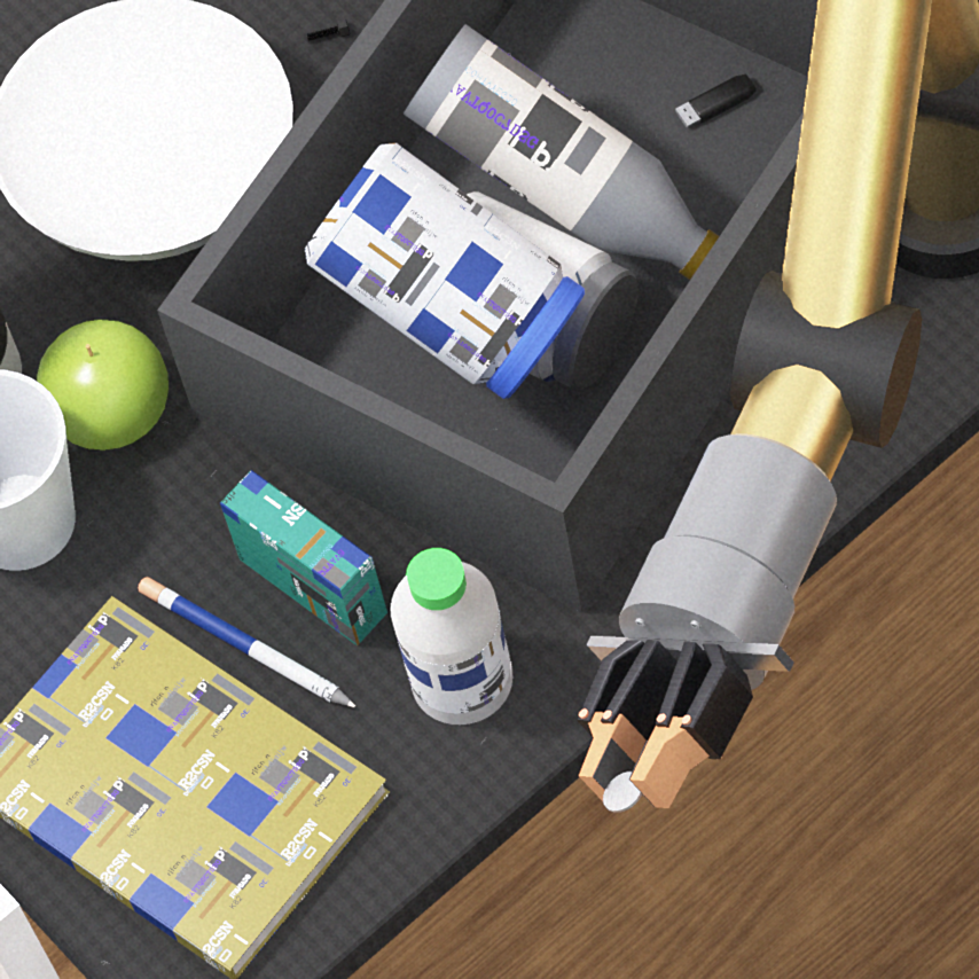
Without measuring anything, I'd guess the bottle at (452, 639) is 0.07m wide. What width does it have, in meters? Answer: 0.06m
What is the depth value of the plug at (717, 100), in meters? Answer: 2.37m
